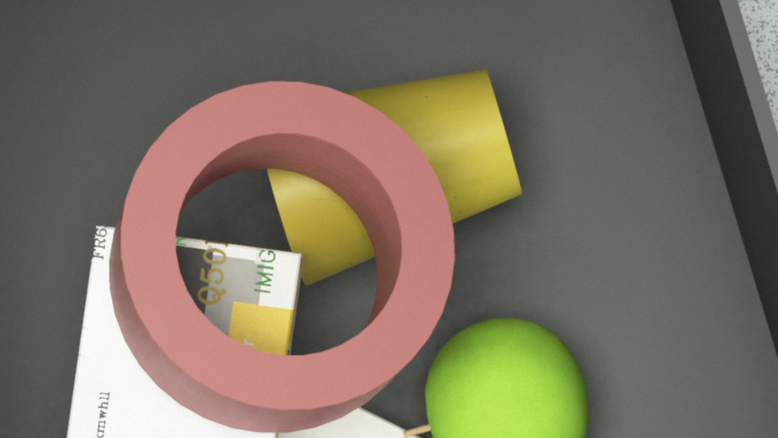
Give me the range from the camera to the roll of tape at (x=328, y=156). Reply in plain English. Measured from the camera, the roll of tape at (x=328, y=156) is 96.9 centimetres away.
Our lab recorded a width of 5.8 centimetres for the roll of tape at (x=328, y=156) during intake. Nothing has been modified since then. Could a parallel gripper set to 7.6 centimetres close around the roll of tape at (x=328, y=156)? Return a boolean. true
